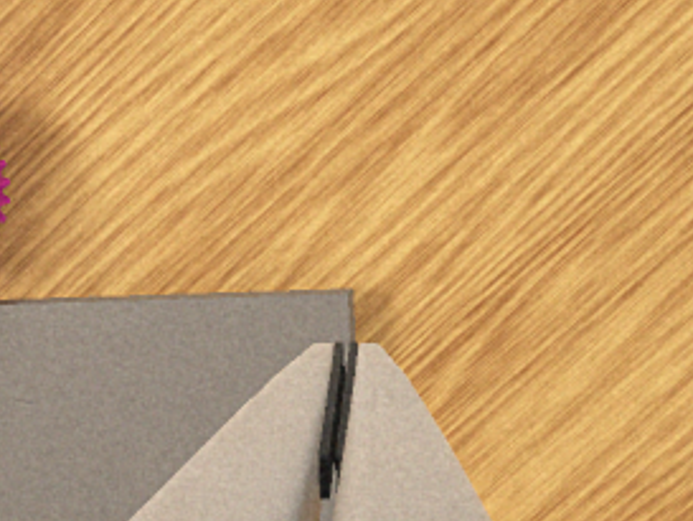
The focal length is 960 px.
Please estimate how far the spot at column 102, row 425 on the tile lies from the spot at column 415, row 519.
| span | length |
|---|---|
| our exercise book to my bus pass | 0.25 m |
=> about 0.127 m
